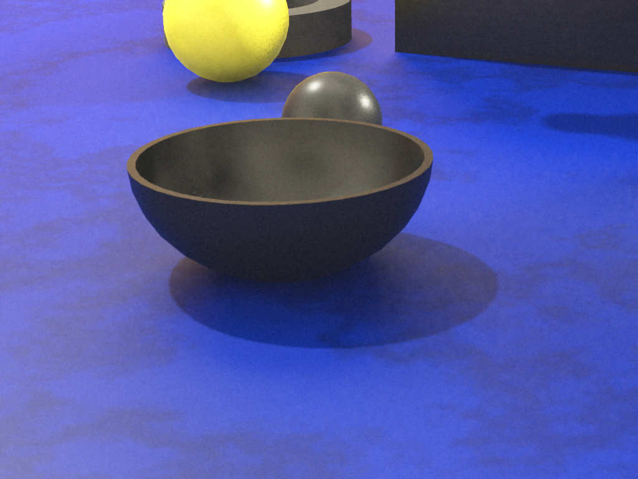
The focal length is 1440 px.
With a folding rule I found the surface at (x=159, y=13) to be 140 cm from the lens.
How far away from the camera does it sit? 140 cm
